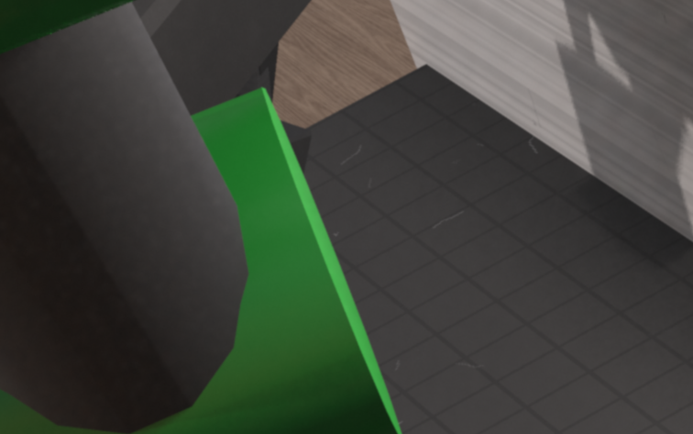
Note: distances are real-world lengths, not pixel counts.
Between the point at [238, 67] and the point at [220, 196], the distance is 29 cm.
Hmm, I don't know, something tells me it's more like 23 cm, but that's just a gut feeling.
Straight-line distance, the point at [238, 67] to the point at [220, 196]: 29 cm.
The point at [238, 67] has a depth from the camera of 97 cm.
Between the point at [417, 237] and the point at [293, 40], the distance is 240 cm.
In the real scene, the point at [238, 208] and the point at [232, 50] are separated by 27 cm, point to point.
